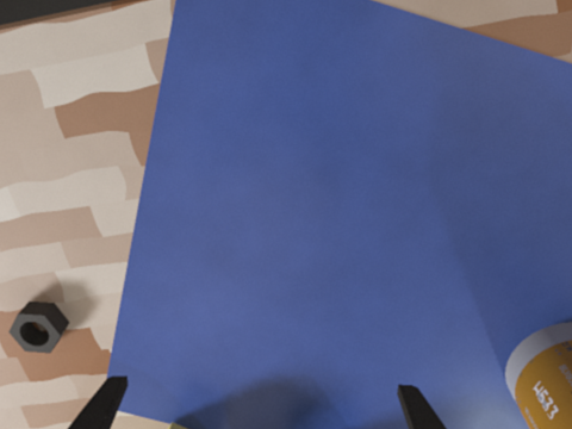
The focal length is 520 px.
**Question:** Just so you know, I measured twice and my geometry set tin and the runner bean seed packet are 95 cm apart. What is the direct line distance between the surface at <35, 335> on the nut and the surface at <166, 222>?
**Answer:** 10.9 cm.

